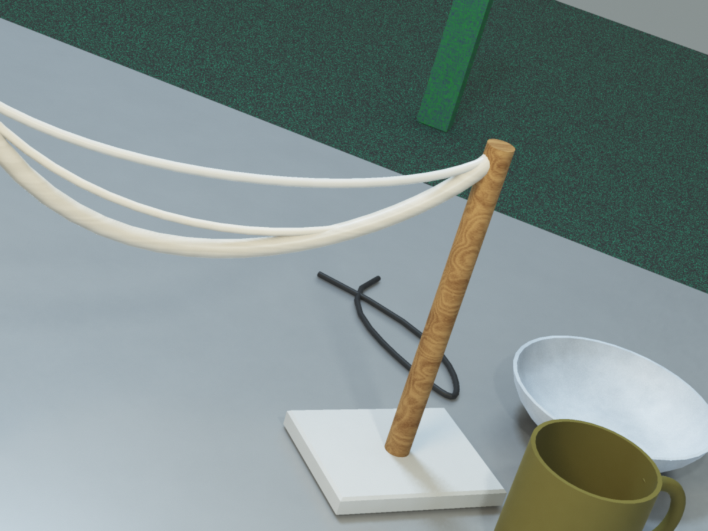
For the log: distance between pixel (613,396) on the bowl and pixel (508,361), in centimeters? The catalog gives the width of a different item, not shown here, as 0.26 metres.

Roughly 9.1 cm

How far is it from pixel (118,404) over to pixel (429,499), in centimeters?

Roughly 22.2 cm

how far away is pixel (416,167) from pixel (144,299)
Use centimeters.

Roughly 253 cm

